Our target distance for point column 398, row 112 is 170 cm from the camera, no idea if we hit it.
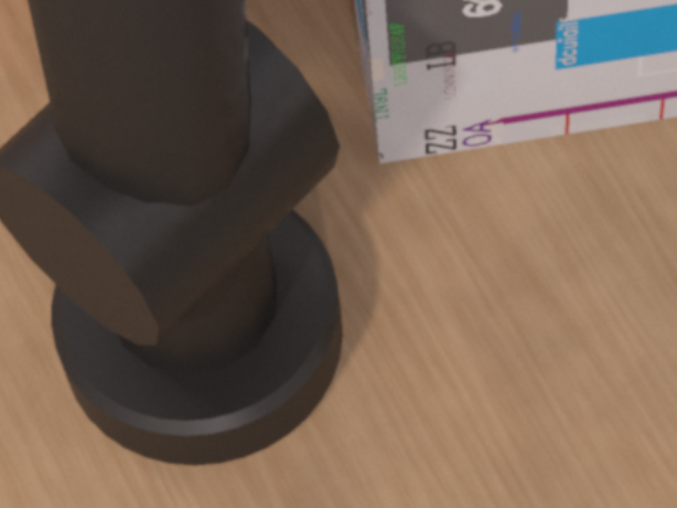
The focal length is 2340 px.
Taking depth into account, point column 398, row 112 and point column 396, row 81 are 2.1 cm apart.
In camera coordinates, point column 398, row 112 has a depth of 90.3 cm.
